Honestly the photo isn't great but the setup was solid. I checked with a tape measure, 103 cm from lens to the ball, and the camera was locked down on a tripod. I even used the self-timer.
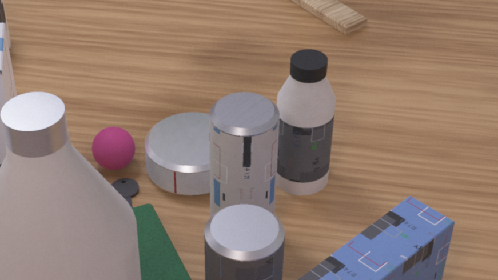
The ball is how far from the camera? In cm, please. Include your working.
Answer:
Distance = 103.0 cm (your figure)
There's nothing to calculate: the depth is 103.0 cm.
